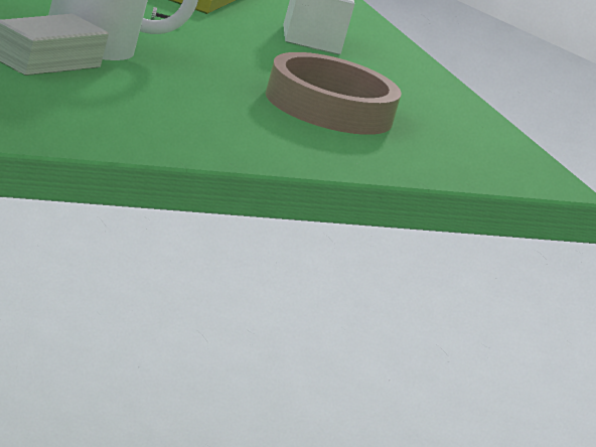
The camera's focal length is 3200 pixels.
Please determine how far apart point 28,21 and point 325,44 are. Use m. about 0.29m
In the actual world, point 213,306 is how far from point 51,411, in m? about 0.46m
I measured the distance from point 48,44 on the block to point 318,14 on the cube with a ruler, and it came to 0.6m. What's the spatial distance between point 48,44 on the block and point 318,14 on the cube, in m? 0.6m
